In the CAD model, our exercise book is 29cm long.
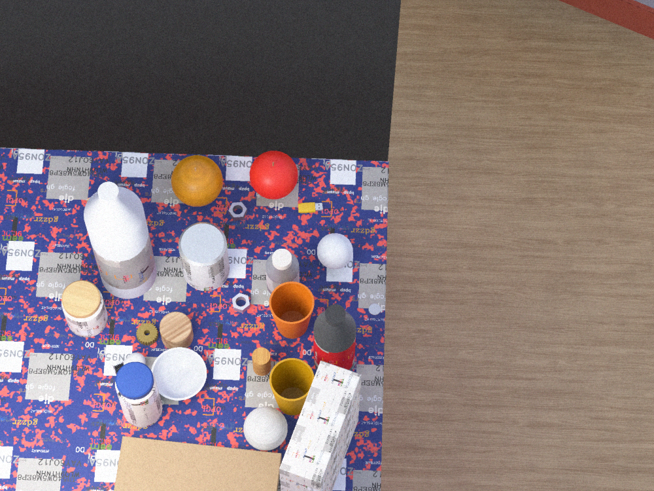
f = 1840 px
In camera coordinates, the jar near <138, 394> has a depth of 268cm.
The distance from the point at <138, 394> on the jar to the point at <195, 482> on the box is 17cm.
